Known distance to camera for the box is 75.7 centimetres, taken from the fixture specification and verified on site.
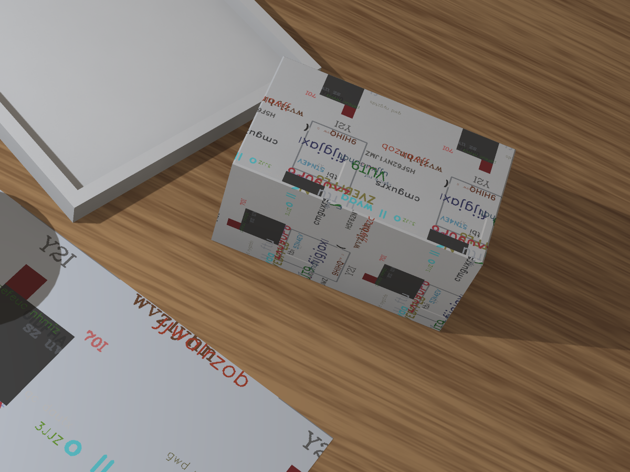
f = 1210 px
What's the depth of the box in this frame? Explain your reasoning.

Distance from the camera = 75.7 cm, as given
There's nothing to calculate: the depth is 75.7 cm.
